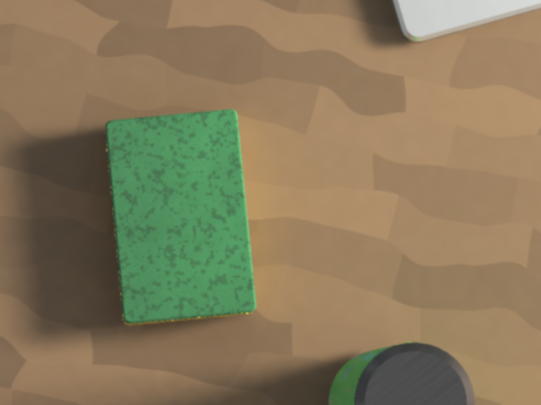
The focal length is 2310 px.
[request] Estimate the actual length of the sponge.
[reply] 10.1 cm end to end.
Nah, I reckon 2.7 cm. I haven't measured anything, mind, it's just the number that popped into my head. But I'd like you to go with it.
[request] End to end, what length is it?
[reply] close to 10.1 cm
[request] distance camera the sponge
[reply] Roughly 113 cm from the viewpoint.
